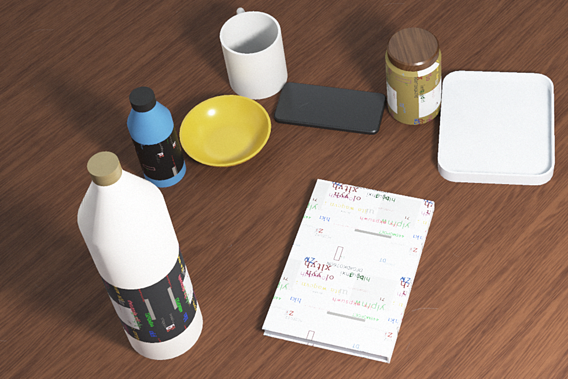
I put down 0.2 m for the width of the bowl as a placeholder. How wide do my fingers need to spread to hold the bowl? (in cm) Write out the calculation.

Distance from the camera ~ 146.6 cm
Edges: (179, 138), (270, 123)
Size in the image = sqrt((270 - 179)**2 + (138 - 123)**2) = 92 px
Focal length ~ 1130 px
Actual size = distance from the camera * size in the image / focal length = 146.6 * 92 / 1130 = 11.9 cm
